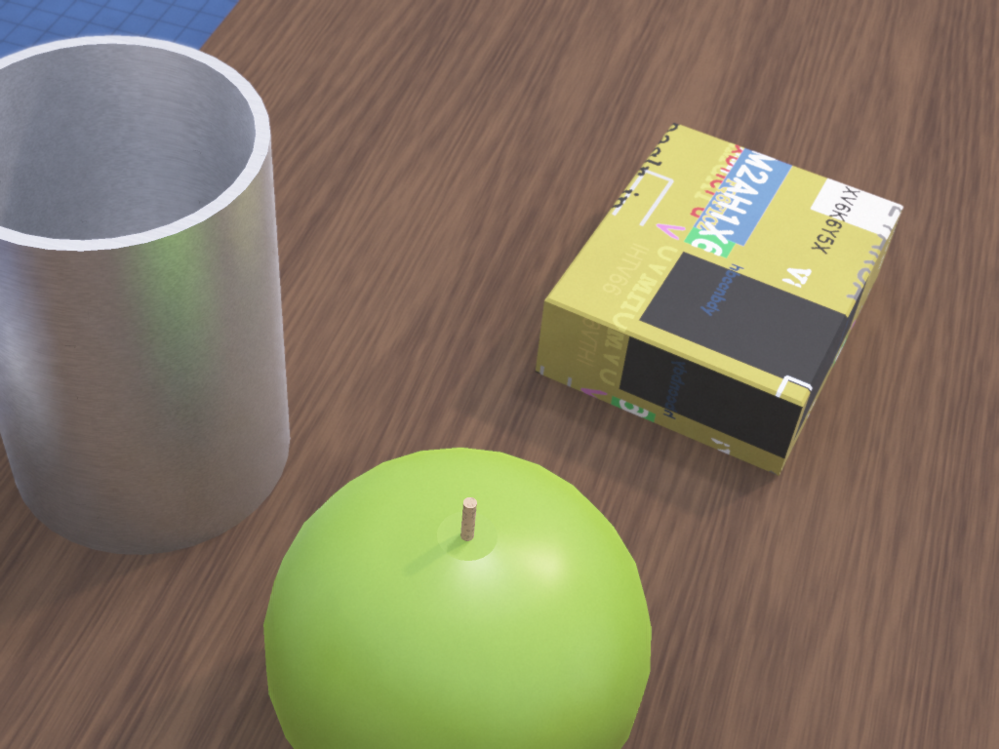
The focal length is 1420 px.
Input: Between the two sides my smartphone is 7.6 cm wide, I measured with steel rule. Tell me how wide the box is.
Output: 7.3 cm
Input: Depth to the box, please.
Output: 37.5 cm
